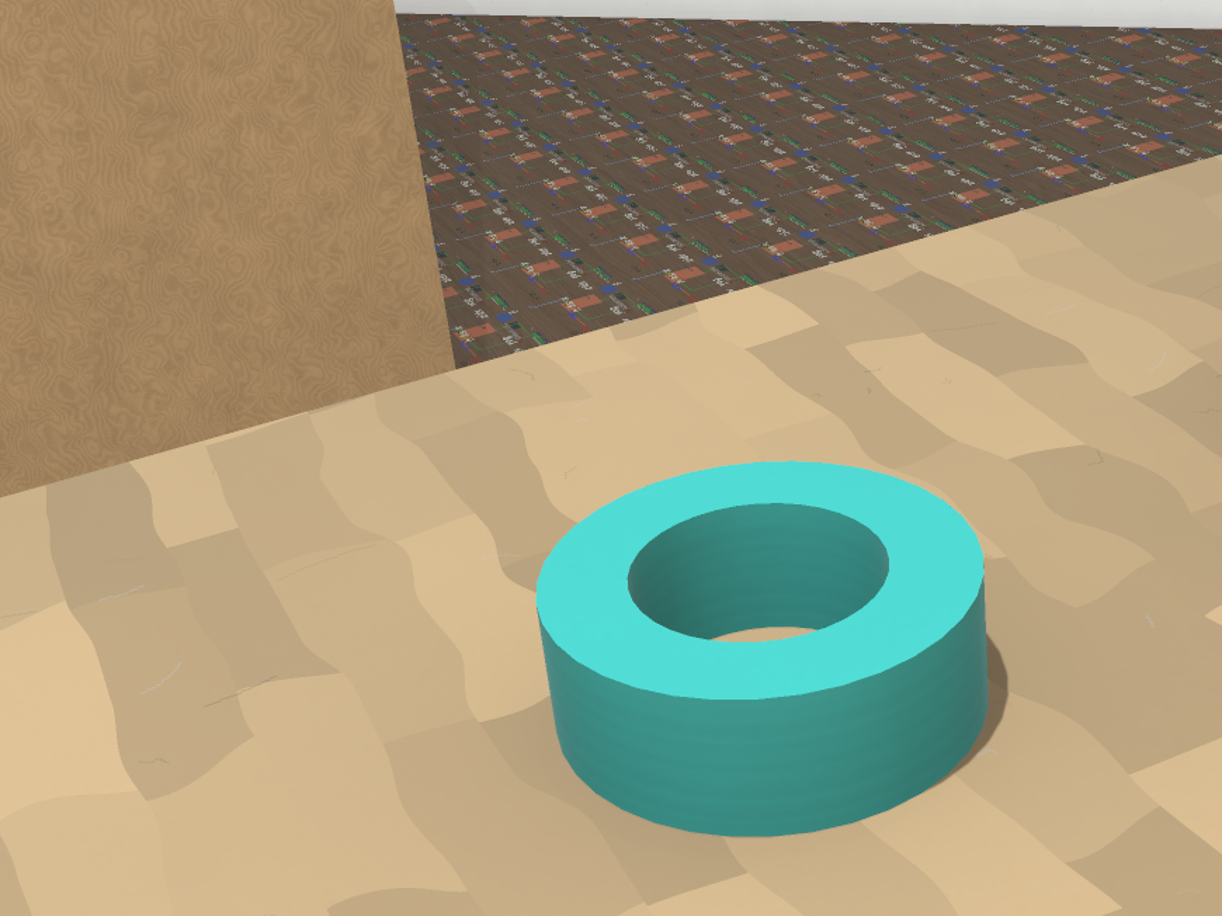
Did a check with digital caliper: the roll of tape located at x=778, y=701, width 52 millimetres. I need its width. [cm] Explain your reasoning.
True size = 5.2 cm (from the question)
So the width is 5.2 cm.
